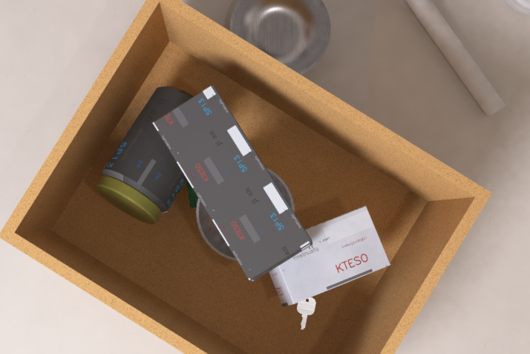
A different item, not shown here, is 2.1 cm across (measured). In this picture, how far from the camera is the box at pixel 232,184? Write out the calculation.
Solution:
True size ≈ 7.3 cm
Opposite edges: (202, 202), (262, 164)
Size in the image = √((262 - 202)² + (202 - 164)²) = 71 px
Focal length ≈ 960 px
Depth = focal length · true size / size in the image = 960 · 7.3 / 71 = 98.7 cm
